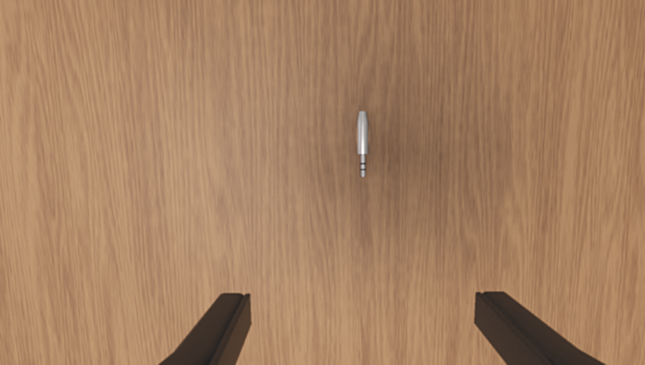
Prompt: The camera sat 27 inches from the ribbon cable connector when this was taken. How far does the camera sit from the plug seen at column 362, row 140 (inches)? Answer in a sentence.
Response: Relative to the camera, the plug seen at column 362, row 140 sits at a depth of 8.1 inches.

